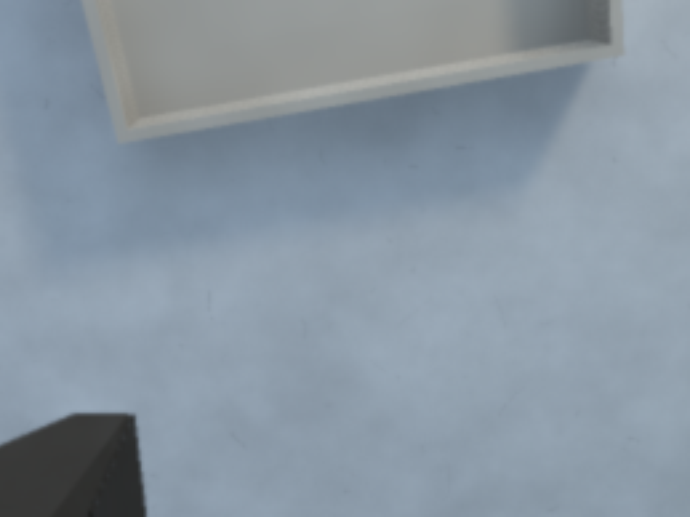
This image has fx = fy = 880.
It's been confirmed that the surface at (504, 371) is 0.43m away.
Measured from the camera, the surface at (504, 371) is 0.43m away.
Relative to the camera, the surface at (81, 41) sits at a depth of 0.37m.
